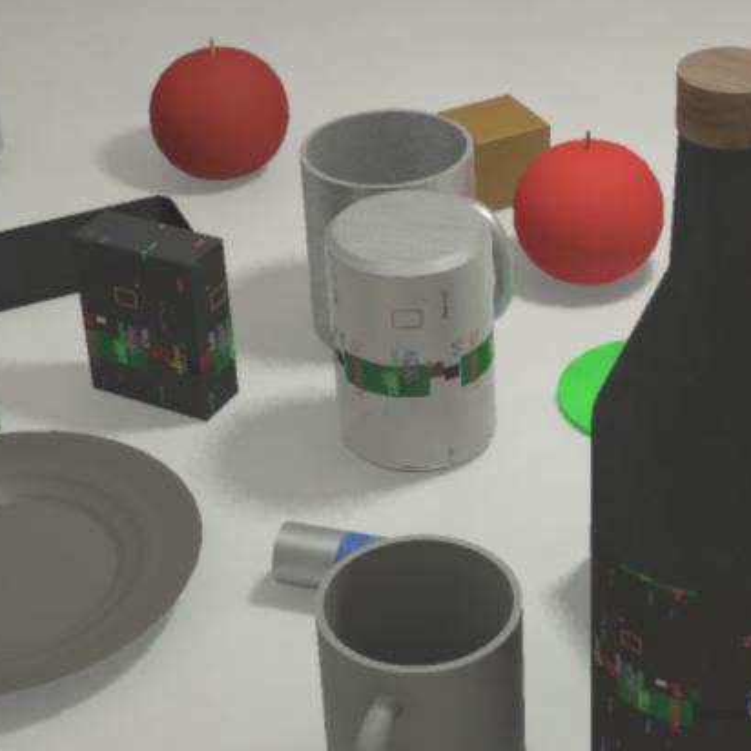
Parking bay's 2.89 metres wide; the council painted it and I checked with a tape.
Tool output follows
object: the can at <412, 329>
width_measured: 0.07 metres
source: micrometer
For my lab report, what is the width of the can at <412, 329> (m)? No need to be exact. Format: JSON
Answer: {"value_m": 0.07}
